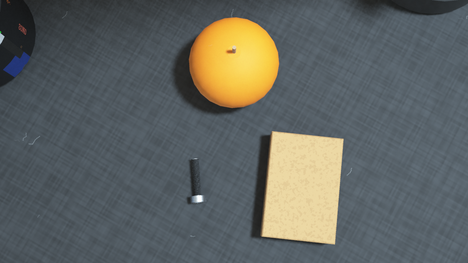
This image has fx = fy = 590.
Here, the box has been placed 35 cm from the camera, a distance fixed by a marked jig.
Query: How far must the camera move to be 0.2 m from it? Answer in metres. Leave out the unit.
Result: 0.15
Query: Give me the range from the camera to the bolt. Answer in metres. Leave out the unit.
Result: 0.36
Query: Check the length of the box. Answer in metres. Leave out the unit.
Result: 0.062
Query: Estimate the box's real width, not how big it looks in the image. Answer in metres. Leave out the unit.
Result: 0.044
